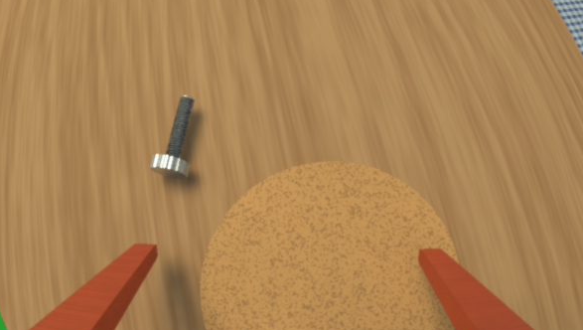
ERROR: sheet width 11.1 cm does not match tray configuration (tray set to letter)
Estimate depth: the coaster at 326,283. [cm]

13.4 cm.

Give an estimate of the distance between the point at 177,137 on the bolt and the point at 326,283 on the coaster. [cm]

7.4 cm.

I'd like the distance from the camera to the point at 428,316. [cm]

12.8 cm.

